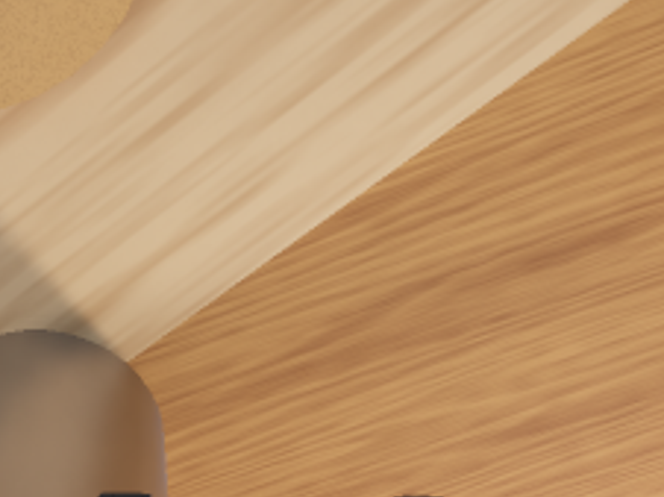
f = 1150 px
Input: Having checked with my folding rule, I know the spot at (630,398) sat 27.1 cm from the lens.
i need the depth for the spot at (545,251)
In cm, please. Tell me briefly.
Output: 25.6 cm from the camera.
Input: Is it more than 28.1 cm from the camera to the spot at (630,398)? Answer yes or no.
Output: No.
